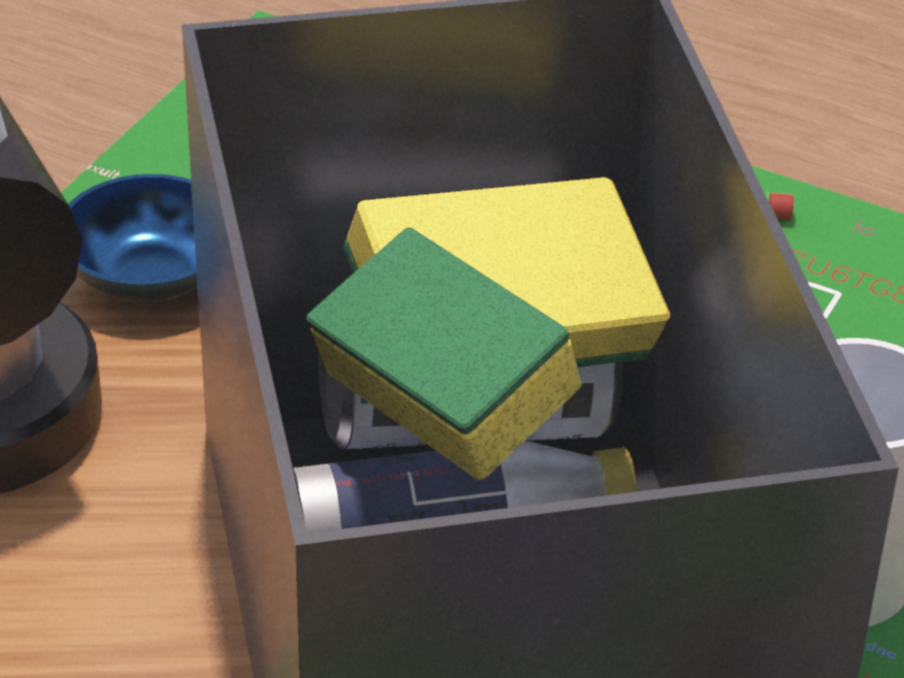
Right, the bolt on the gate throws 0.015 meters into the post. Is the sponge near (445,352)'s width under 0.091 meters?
Yes
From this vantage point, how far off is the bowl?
1.236 meters
